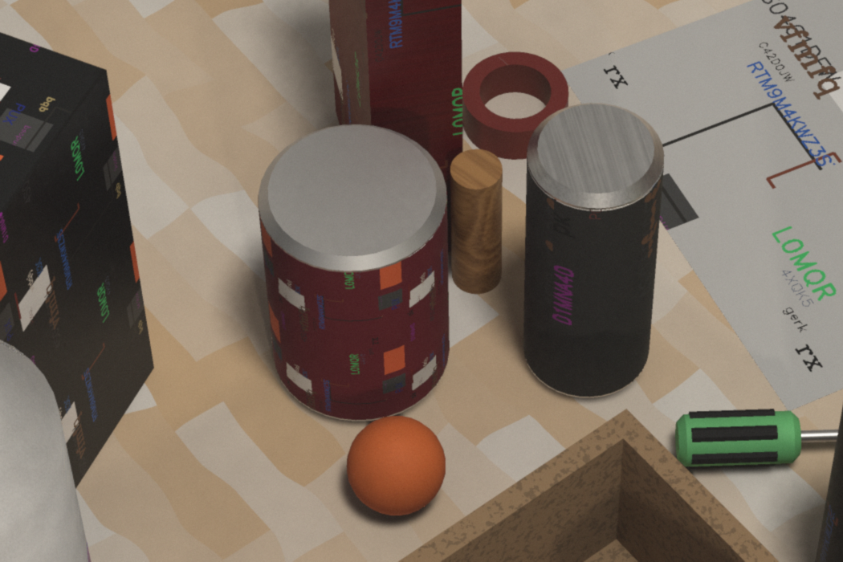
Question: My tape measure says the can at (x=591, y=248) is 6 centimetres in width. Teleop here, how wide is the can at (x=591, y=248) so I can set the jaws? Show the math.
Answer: Actual span ≈ 6.0 cm, as given
No estimate is needed, so the answer is 6.0 cm.
